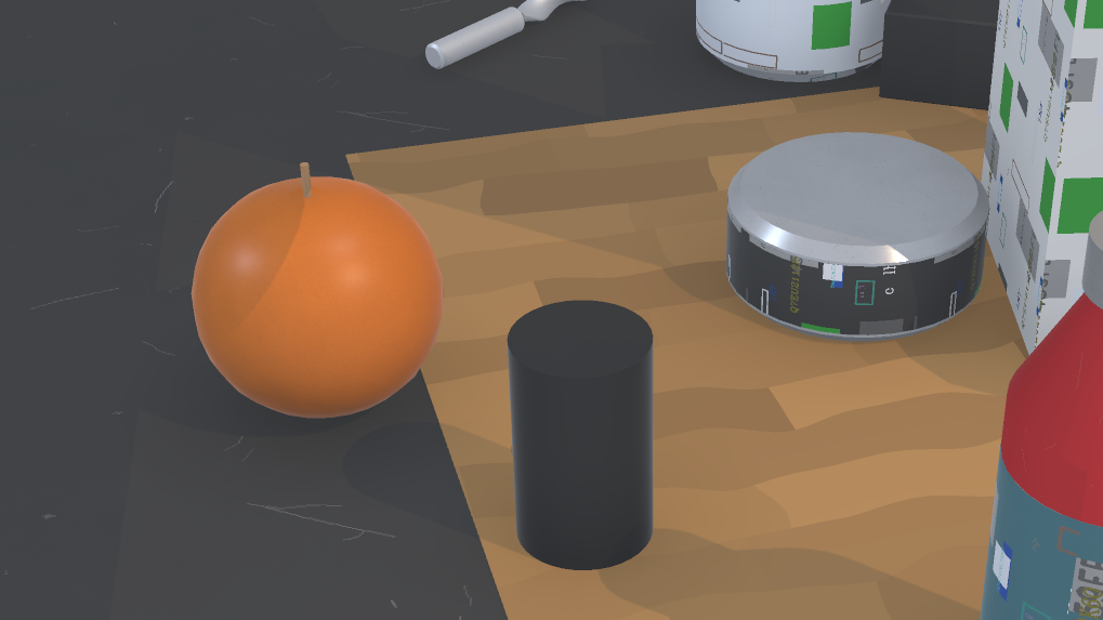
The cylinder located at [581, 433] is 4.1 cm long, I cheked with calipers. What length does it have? 4.1 cm
